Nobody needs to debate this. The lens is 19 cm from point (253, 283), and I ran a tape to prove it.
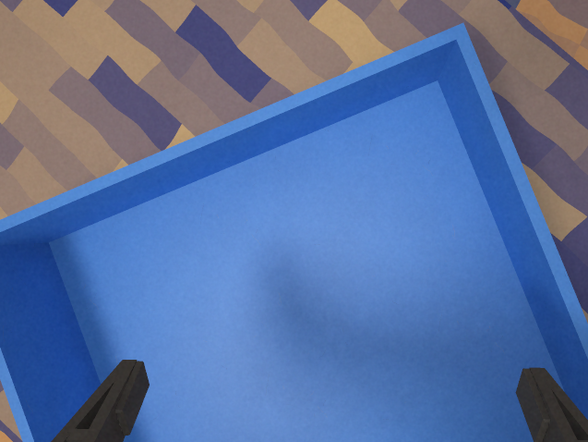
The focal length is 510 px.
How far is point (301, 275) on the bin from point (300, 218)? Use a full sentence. The 3D distance between point (301, 275) on the bin and point (300, 218) comes to 2.1 cm.
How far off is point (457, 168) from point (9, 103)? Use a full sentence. The straight-line distance between point (9, 103) and point (457, 168) is 17.6 cm.
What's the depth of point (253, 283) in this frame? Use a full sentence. The distance between the lens and point (253, 283) is 19 cm.
